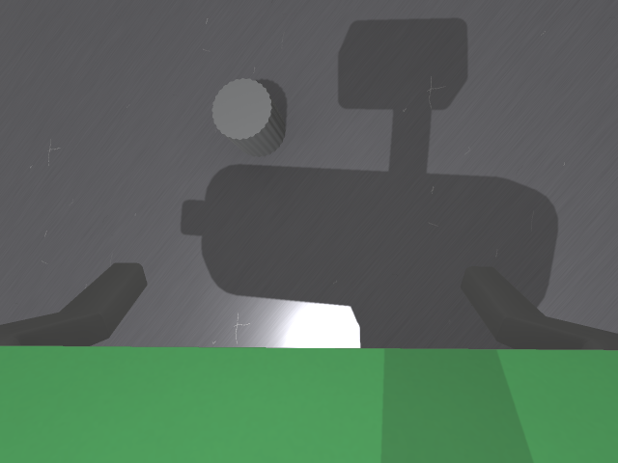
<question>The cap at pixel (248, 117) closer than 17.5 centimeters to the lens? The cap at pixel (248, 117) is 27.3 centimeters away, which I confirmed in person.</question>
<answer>no</answer>
